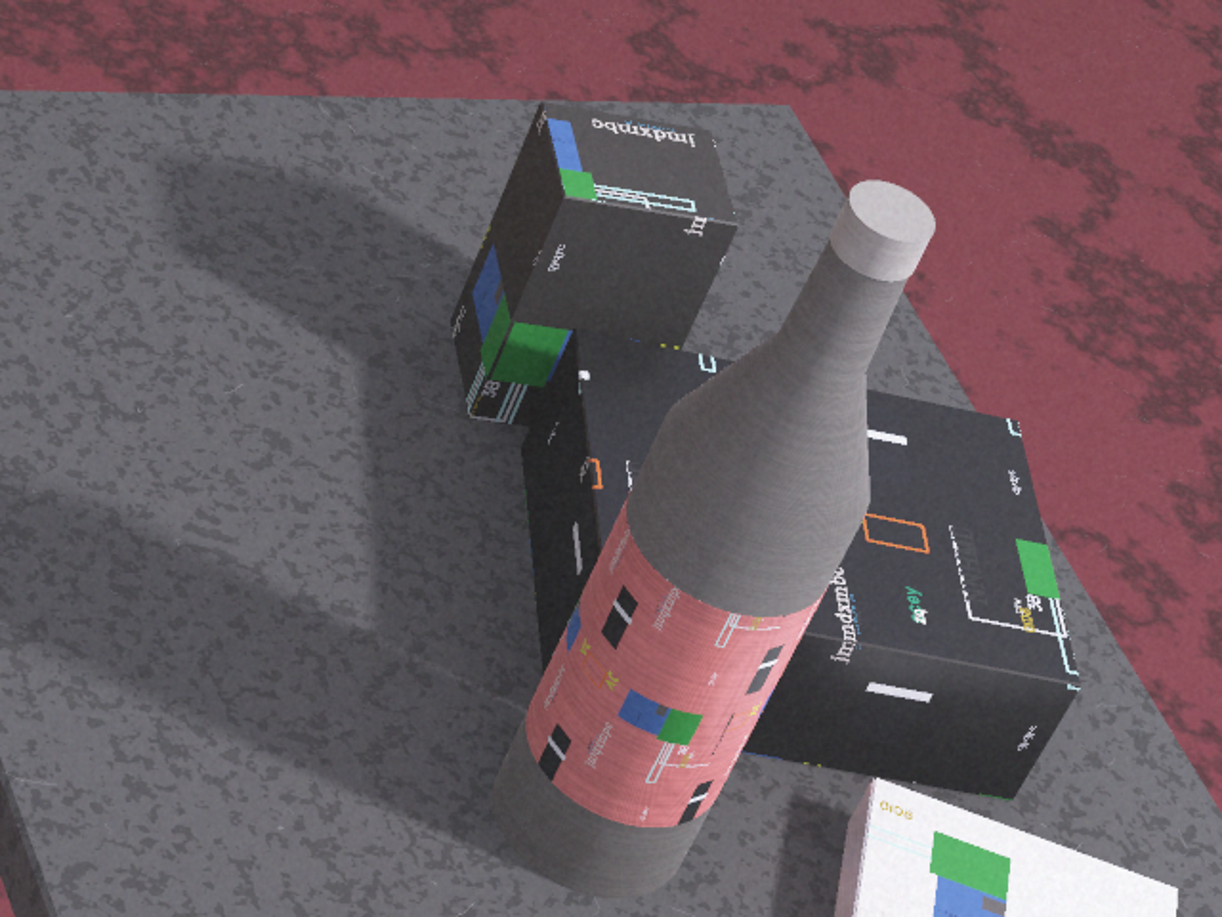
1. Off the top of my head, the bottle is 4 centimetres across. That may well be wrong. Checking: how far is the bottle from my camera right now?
The bottle is at a depth of 130 centimetres.
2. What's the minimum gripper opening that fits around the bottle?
In reality, the bottle is 7 centimetres wide.
